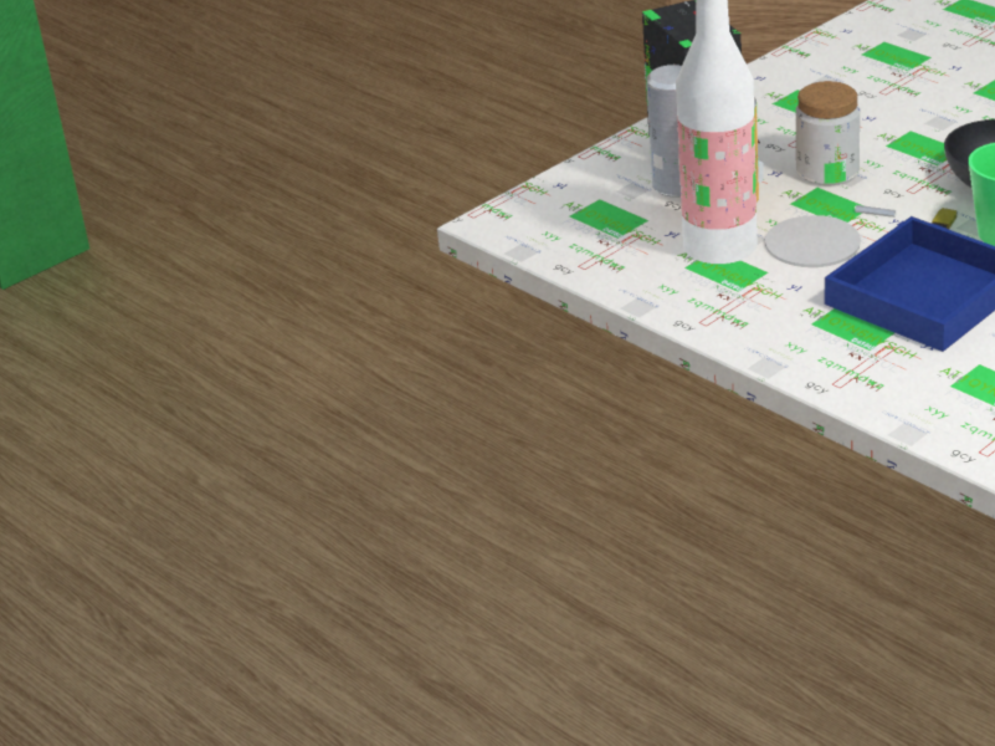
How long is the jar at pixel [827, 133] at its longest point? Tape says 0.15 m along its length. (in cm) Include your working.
Actual size ≈ 15.0 cm (from the question)
No estimate is needed, so the answer is 15.0 cm.
